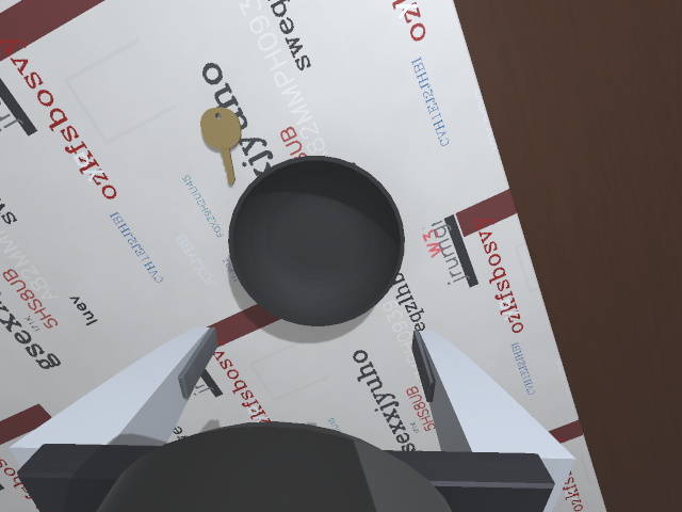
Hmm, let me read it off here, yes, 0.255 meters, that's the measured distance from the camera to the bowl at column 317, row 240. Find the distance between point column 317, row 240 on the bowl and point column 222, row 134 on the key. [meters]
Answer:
0.106 meters
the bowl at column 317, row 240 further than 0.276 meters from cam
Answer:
no
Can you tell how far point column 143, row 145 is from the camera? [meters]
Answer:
0.234 meters
